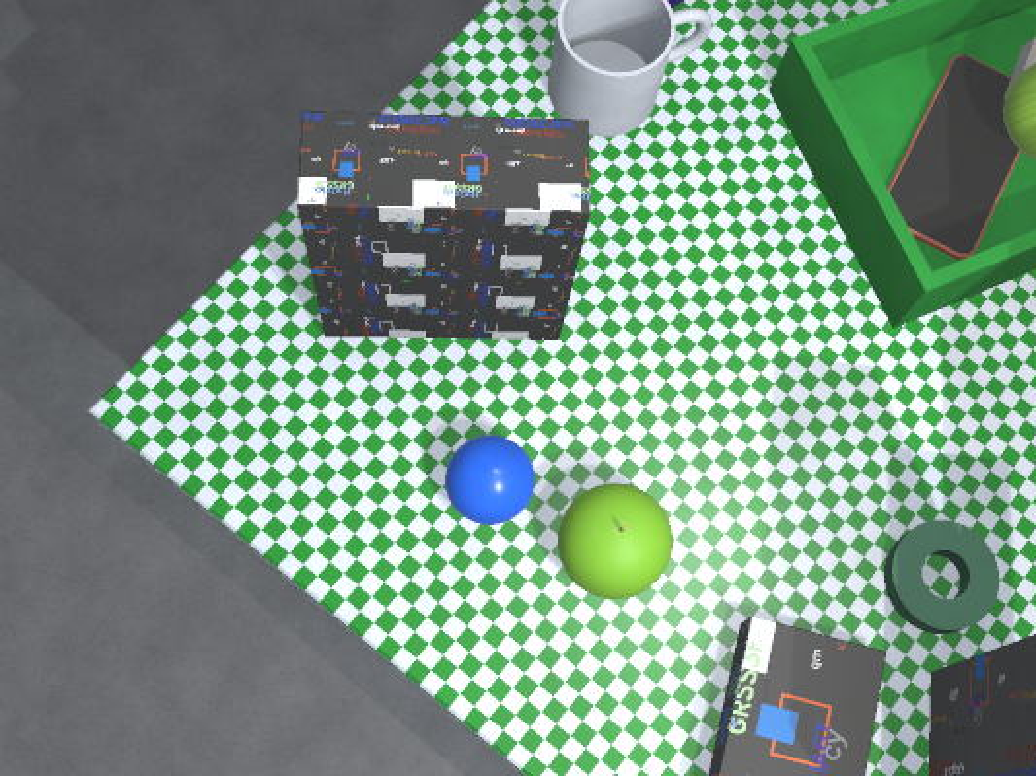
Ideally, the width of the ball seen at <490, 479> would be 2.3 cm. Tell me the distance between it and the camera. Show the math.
Actual size ≈ 5.4 cm
Opposite edges: (446, 480), (533, 480)
Size in the image = 533 - 446 = 87 px
Focal length ≈ 1500 px
Depth = focal length × actual size / size in the image = 1500 × 5.4 / 87 = 93.1 cm
